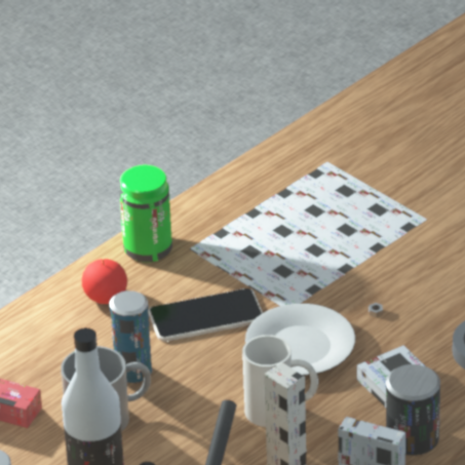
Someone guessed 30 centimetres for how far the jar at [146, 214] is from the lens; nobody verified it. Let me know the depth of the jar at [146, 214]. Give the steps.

Actual span: about 14.7 cm
Opposite edges: (142, 165), (149, 262)
Span in pixels = sqrt((149 - 142)^2 + (262 - 165)^2) = 97 px
Focal length: about 2970 px
Depth = focal length * actual span / span in pixels = 2970 * 14.7 / 97 = 450.1 cm
